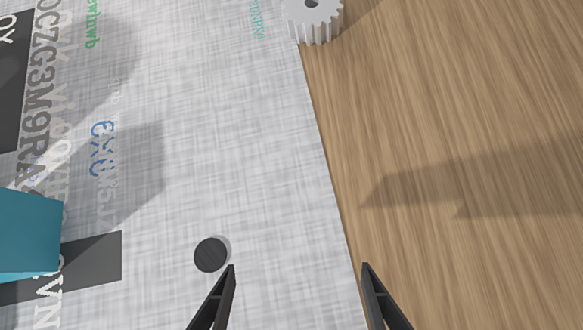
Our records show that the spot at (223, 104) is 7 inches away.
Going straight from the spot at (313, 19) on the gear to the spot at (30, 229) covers 7 inches.
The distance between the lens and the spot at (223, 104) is 7 inches.
